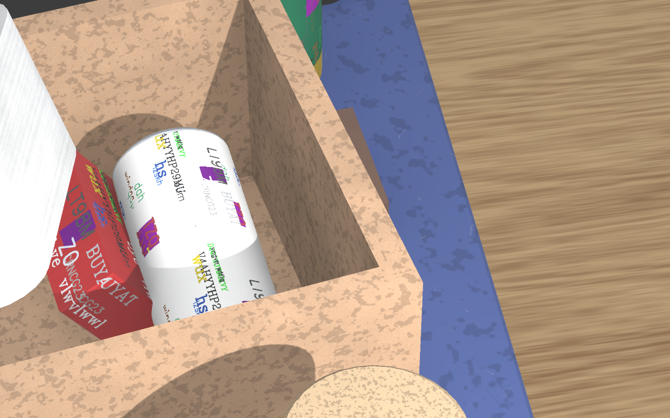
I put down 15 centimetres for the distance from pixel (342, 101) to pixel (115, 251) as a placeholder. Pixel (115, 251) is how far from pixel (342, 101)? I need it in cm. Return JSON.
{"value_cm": 20.4}
